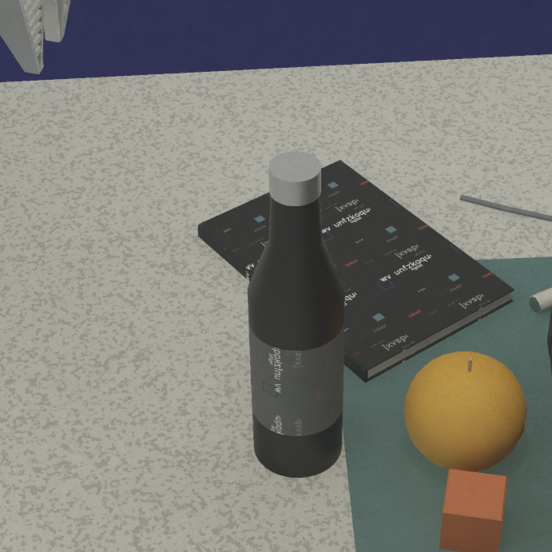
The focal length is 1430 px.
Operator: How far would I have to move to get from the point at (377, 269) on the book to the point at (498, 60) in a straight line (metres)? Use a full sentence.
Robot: The Euclidean distance from the point at (377, 269) on the book to the point at (498, 60) measures 0.343 m.
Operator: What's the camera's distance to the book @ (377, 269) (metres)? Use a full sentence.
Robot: The distance between the lens and the book @ (377, 269) is 1.087 m.
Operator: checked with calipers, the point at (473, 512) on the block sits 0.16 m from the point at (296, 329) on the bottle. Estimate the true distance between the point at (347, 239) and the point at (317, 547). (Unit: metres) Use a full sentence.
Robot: From the point at (347, 239) to the point at (317, 547) it is 0.303 m.
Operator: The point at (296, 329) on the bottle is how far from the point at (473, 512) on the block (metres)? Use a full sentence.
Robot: The segment joining the point at (473, 512) on the block and the point at (296, 329) on the bottle has a length of 0.16 m.
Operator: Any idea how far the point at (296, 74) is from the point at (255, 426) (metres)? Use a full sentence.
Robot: In the real scene, the point at (296, 74) and the point at (255, 426) are separated by 0.488 m, point to point.
